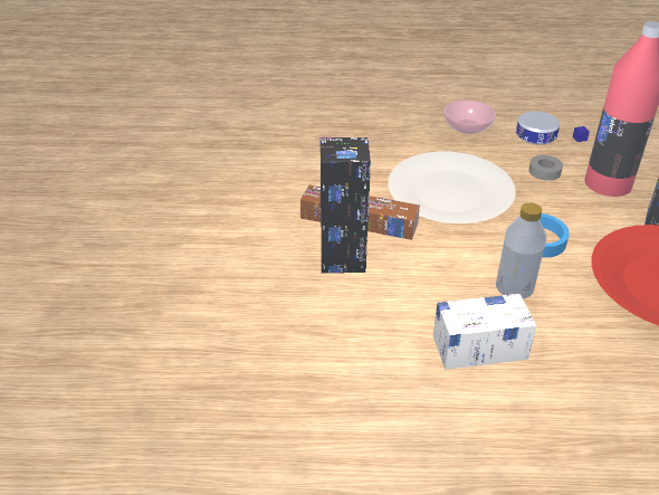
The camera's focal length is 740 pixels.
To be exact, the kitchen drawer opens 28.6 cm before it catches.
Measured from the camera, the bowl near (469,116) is 158.5 cm away.
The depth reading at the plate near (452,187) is 138.7 cm.
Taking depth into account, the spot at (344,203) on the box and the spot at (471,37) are 100.1 cm apart.
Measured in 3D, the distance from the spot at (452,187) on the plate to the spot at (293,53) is 67 cm.
